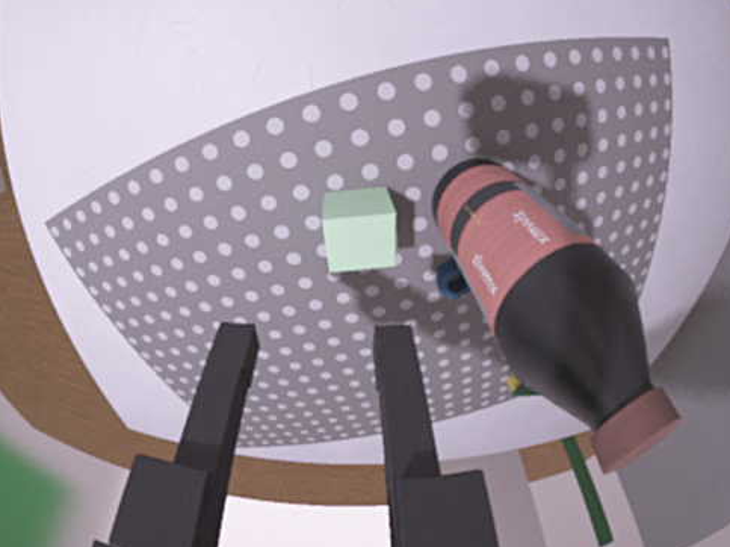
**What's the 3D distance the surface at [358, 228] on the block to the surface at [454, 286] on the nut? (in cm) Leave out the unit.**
10.7

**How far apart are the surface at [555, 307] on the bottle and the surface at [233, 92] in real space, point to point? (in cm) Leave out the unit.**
18.8

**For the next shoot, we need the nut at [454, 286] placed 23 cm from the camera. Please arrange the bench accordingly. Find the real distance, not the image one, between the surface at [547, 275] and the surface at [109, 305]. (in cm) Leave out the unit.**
33.3

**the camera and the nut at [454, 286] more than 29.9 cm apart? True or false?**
false

